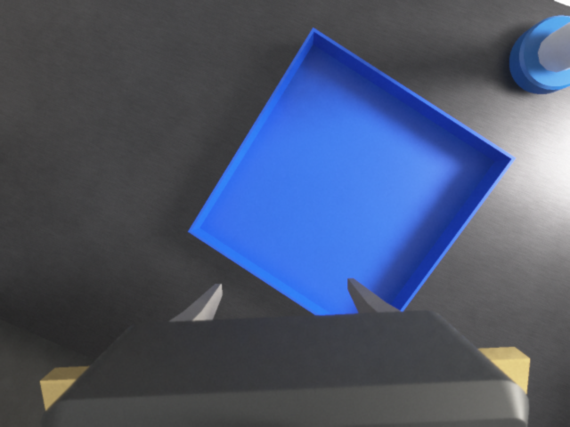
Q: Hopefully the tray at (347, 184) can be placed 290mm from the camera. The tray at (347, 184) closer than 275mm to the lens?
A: No
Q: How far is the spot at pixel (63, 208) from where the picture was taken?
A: 422mm
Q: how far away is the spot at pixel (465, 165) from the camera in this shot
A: 376mm
